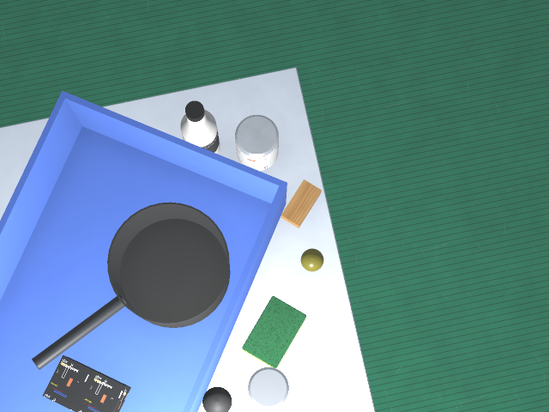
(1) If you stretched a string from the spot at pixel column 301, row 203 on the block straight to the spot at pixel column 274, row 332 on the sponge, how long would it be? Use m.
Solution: 0.23m
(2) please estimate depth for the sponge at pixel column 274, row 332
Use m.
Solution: 1.85m
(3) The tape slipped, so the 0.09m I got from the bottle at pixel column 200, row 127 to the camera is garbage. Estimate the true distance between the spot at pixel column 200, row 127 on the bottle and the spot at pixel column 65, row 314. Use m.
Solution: 0.41m
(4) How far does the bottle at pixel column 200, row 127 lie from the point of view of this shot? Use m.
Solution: 1.77m
